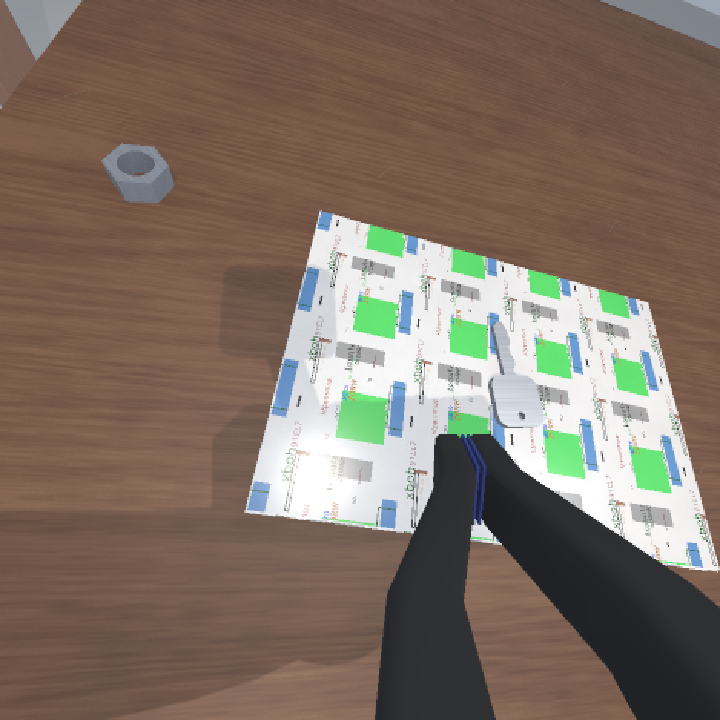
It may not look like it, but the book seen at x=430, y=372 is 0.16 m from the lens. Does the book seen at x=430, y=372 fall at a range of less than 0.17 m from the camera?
yes
